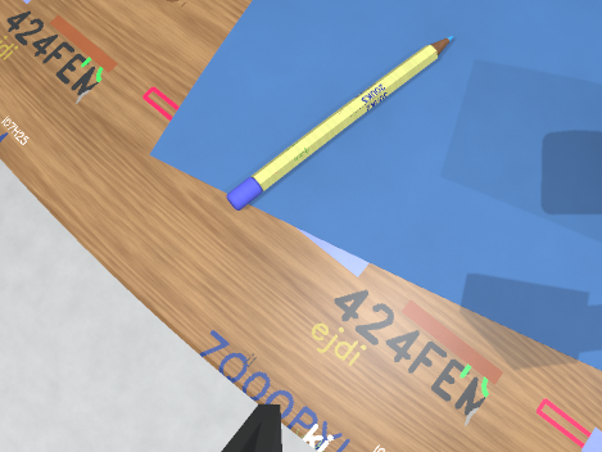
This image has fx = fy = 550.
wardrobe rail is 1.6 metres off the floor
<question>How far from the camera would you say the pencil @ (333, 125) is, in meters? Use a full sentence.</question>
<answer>The pencil @ (333, 125) has a depth from the camera of 0.246 metres.</answer>
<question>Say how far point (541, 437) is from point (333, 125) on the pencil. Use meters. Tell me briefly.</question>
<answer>Straight-line distance, point (333, 125) on the pencil to point (541, 437): 0.172 metres.</answer>
